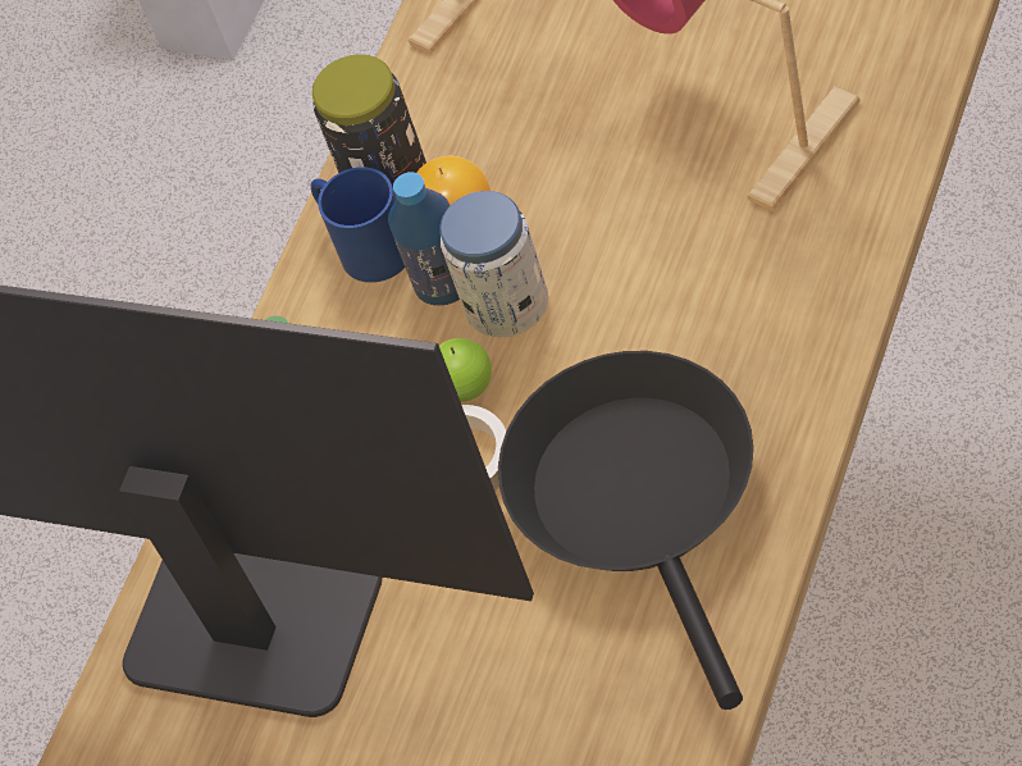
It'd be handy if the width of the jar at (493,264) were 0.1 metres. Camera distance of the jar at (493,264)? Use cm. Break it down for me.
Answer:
Physical size ≈ 8.2 cm
Edge pixels: (452, 277), (534, 250)
Size in the image = √((534 - 452)² + (277 - 250)²) = 86 px
Focal length ≈ 2460 px
Distance from the camera = focal length · physical size / size in the image = 2460 · 8.2 / 86 = 234.6 cm
